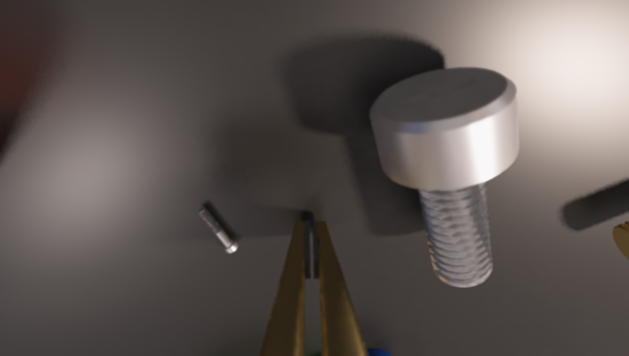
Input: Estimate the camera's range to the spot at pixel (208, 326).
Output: 17.1 centimeters
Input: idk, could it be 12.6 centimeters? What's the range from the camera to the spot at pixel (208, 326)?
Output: 17.1 centimeters
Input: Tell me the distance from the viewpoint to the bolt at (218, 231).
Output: 14.4 centimeters
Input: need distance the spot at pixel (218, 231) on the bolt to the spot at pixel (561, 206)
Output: 13 centimeters
